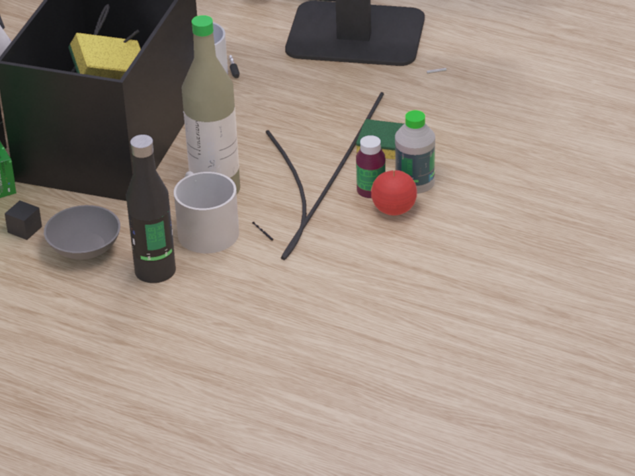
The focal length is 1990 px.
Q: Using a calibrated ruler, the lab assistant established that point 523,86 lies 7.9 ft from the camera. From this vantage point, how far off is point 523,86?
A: 7.9 ft.
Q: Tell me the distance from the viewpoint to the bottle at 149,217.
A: About 6.8 ft.
